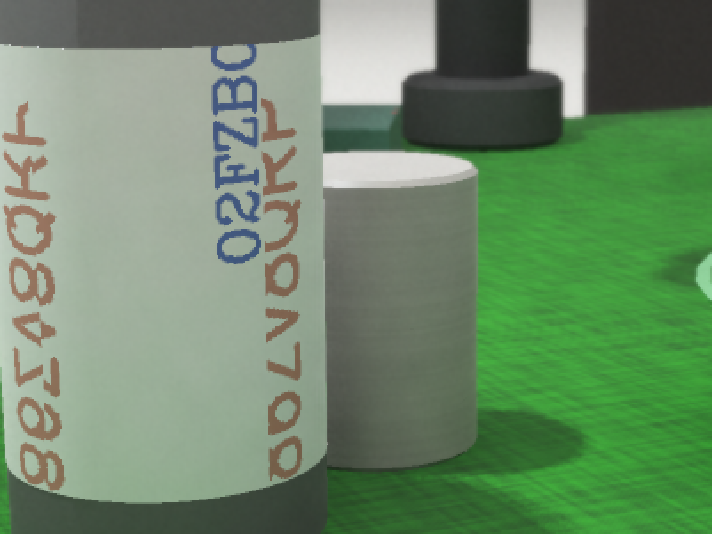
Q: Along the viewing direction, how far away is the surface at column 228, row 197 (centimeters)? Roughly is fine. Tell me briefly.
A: The depth is 30 cm.
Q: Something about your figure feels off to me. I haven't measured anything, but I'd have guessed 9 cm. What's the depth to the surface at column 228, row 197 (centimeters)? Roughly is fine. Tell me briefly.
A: 30 cm.
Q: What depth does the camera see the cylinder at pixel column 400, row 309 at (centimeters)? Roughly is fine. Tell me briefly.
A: Close to 36 cm.
